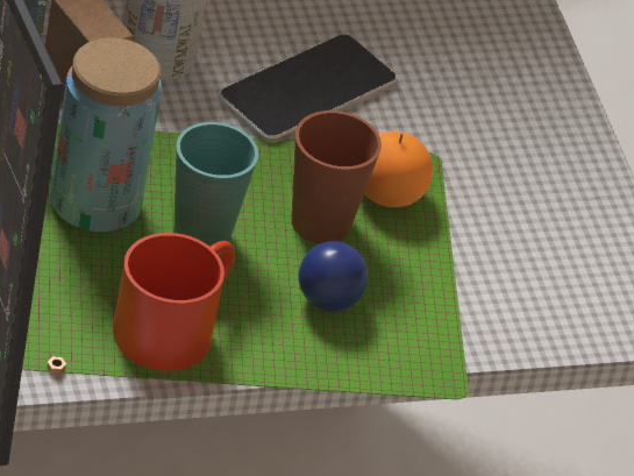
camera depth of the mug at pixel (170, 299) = 10 feet
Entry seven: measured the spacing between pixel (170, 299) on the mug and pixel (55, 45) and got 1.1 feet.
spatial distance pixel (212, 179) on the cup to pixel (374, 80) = 1 foot
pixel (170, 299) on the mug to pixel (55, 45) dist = 1.1 feet
